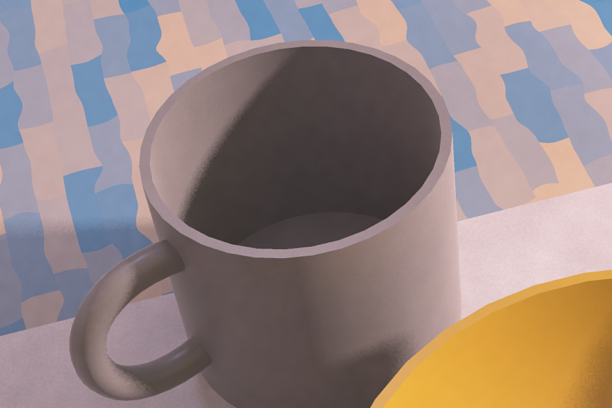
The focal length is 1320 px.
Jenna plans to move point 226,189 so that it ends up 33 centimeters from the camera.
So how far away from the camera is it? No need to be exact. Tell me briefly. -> About 42 centimeters from the camera.
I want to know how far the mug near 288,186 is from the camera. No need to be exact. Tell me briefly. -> Roughly 43 centimeters from the viewpoint.
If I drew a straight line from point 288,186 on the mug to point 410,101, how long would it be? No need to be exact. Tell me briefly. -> That's roughly 6 centimeters.
